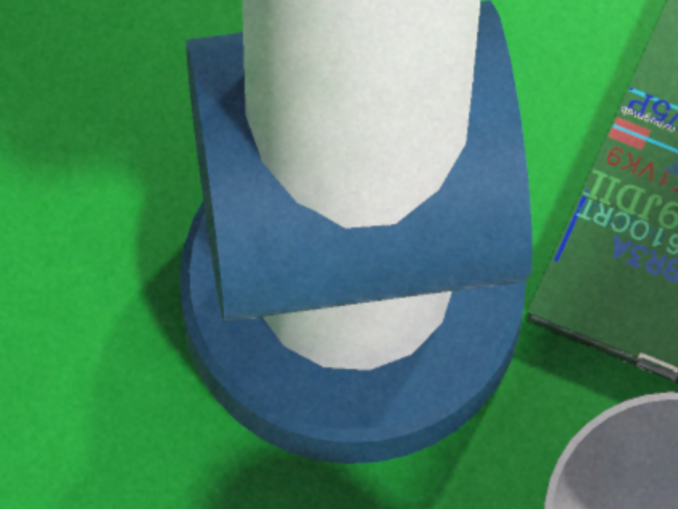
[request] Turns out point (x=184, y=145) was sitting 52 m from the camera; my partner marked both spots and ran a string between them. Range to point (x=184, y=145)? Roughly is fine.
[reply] 52 m can't be right. It looks like about 1.7 m.
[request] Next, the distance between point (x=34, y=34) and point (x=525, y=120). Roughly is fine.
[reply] 0.2 m
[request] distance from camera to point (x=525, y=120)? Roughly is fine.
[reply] 1.7 m
